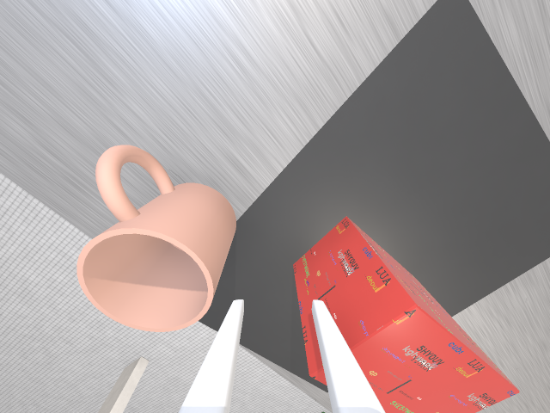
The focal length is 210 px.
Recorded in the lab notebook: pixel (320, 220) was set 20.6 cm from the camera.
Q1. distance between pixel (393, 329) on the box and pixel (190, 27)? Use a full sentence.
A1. Going straight from pixel (393, 329) on the box to pixel (190, 27) covers 23.3 cm.

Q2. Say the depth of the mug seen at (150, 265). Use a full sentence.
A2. The depth at the mug seen at (150, 265) is 17.5 cm.

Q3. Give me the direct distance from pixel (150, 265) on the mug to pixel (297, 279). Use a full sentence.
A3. Between pixel (150, 265) on the mug and pixel (297, 279), the distance is 13.2 cm.

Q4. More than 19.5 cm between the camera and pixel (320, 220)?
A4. Yes.

